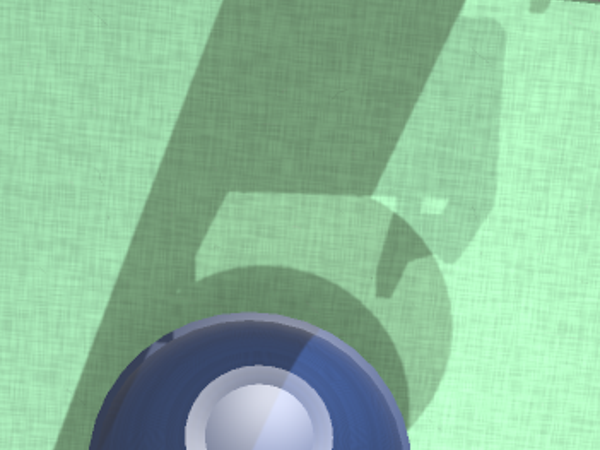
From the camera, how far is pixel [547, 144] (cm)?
27.2 cm
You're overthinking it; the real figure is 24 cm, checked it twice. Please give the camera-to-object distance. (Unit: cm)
24 cm
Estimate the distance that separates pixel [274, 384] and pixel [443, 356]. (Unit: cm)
6.7 cm
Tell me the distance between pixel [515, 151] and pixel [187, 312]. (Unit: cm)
14.1 cm
